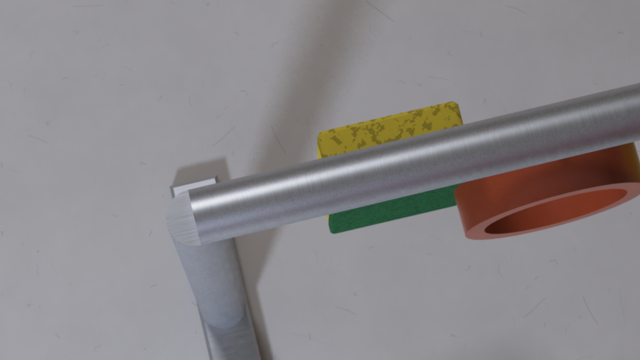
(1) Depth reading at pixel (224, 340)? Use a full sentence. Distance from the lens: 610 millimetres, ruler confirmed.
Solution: Pixel (224, 340) has a depth from the camera of 610 millimetres.
